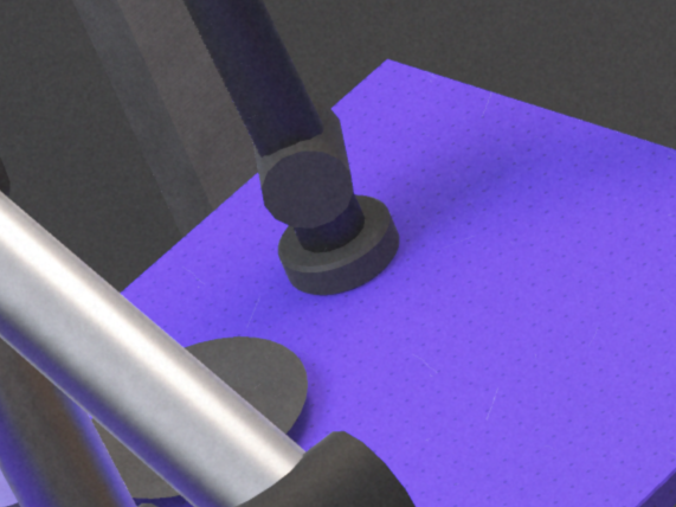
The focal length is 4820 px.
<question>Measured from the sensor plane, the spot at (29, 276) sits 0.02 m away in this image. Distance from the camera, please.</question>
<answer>That 0.02 m doesn't fit this picture. I'd estimate 3.53 m.</answer>
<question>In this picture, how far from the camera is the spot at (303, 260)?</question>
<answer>4.4 m</answer>
